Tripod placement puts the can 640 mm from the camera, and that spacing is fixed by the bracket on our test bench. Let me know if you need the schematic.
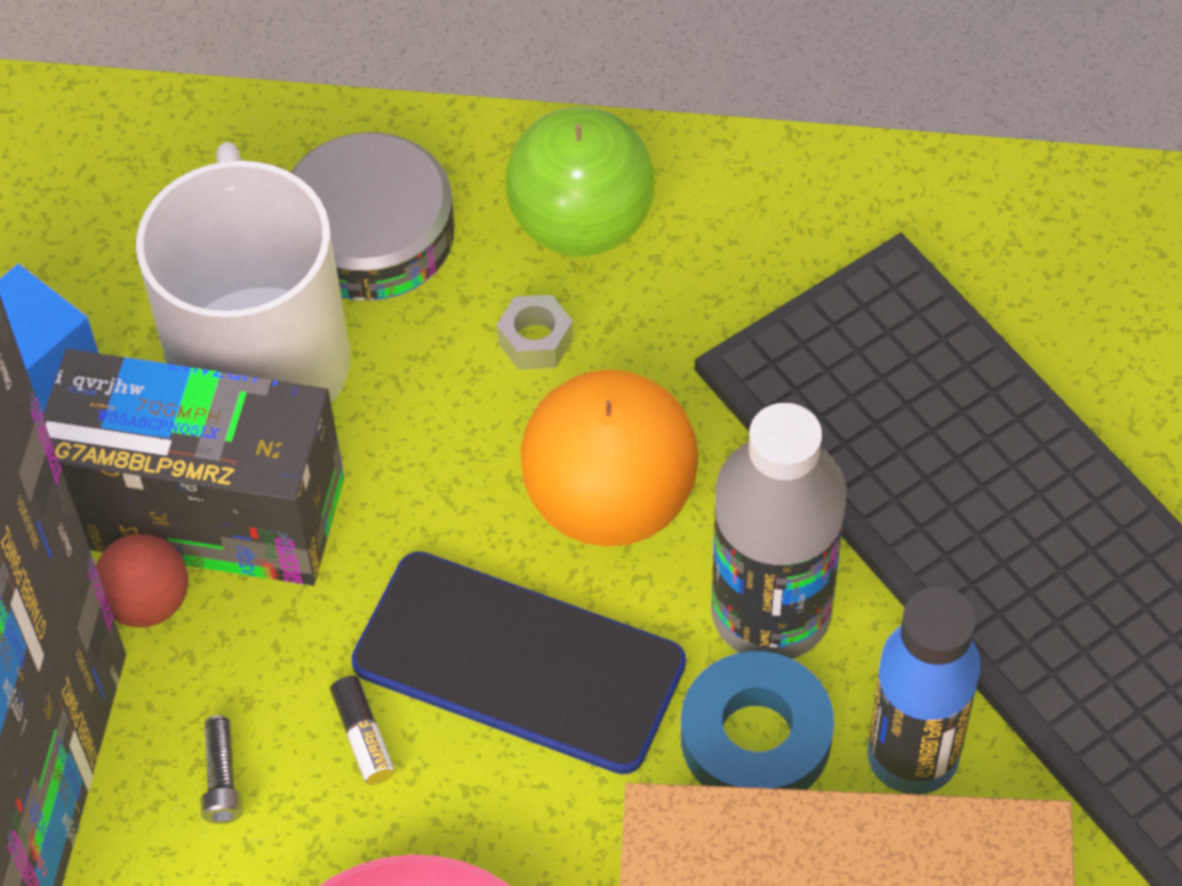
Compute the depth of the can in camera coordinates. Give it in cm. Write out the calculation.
Distance from the camera = 64.0 cm (given)
So the depth is 64.0 cm.
